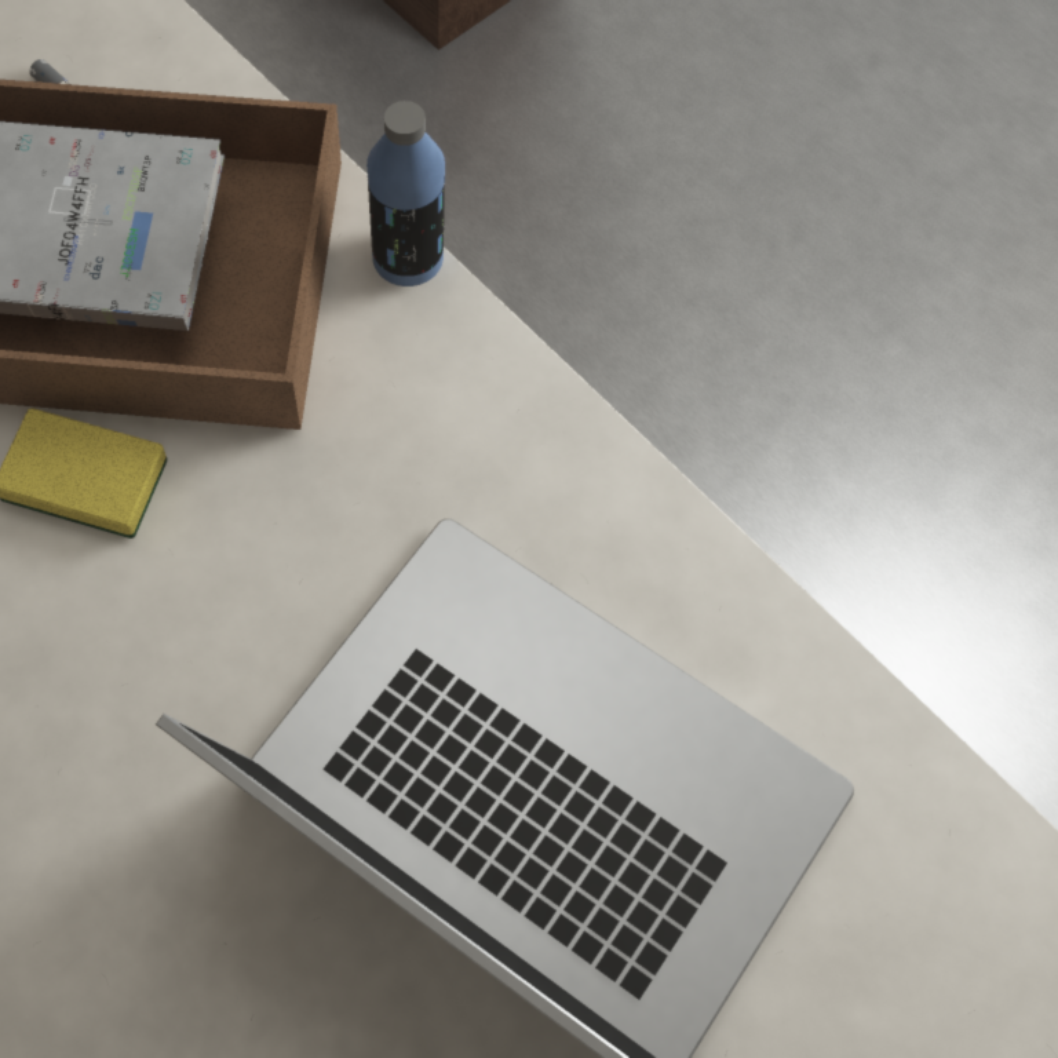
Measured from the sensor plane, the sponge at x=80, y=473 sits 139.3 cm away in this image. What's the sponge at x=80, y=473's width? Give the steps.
Distance = 139.3 cm (given)
Endpoints: (66, 520), (93, 426)
Size in the image = sqrt((93 - 66)**2 + (520 - 426)**2) = 98 px
Focal length ~ 1470 px
Actual size = distance * size in the image / focal length = 139.3 * 98 / 1470 = 9.3 cm
